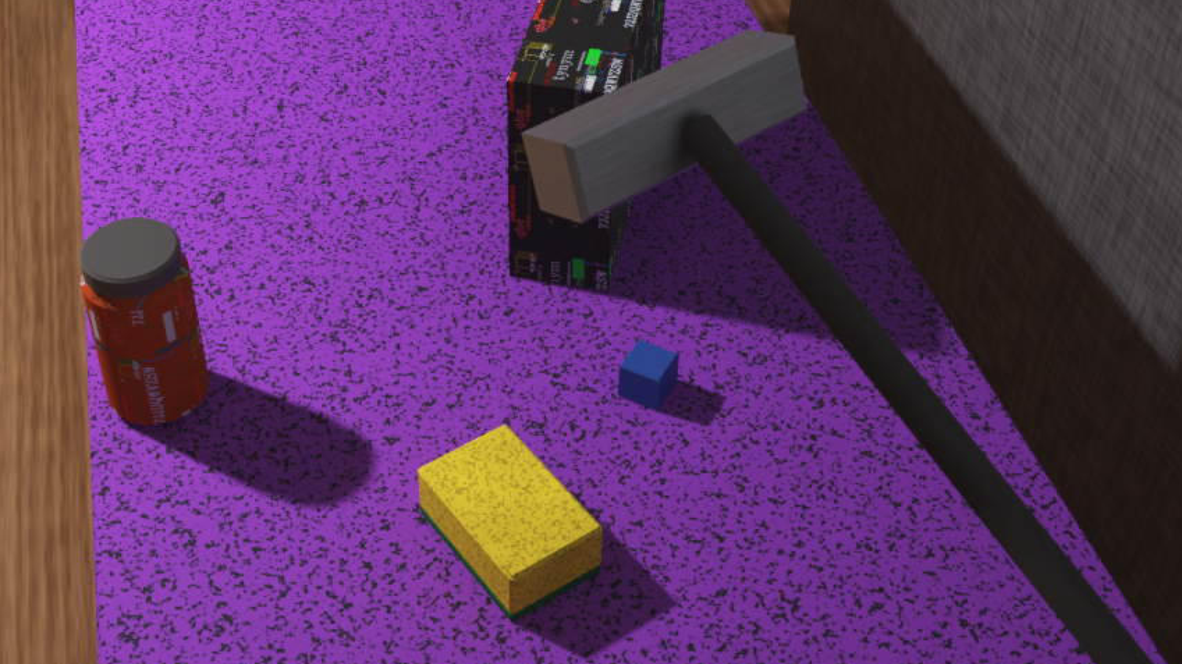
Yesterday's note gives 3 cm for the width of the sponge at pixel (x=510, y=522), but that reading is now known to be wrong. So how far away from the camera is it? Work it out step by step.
Actual size ≈ 6.7 cm
Edge pixels: (460, 560), (557, 480)
Size in the image = √((557 − 460)² + (560 − 480)²) = 126 px
Focal length ≈ 1620 px
Distance = focal length × actual size ÷ size in the image = 1620 × 6.7 ÷ 126 = 86.1 cm
